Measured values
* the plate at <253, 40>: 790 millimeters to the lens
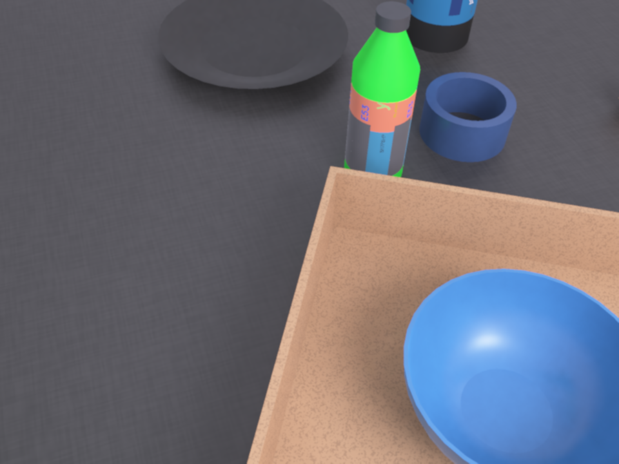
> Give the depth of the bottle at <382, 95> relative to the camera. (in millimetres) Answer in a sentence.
The camera is separated from the bottle at <382, 95> by 553 millimeters.
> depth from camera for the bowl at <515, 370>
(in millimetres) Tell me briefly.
The camera depth at the bowl at <515, 370> is 499 millimeters.
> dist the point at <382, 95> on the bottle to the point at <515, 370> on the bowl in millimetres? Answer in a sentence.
In the real scene, the point at <382, 95> on the bottle and the point at <515, 370> on the bowl are separated by 243 millimeters, point to point.
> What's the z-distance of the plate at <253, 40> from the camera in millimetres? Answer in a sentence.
The range from the camera to the plate at <253, 40> is 790 millimeters.
